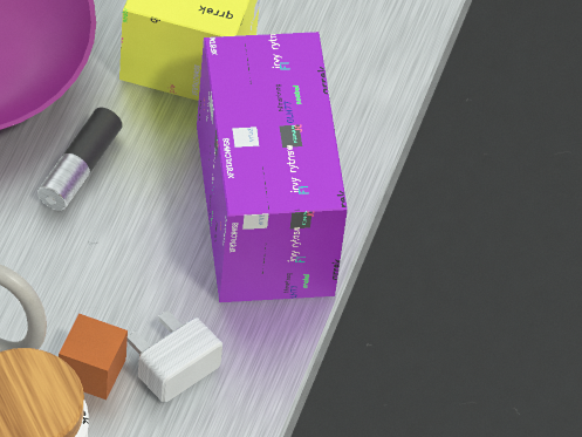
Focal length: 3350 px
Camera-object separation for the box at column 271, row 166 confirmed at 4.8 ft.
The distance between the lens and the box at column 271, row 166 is 4.8 ft.
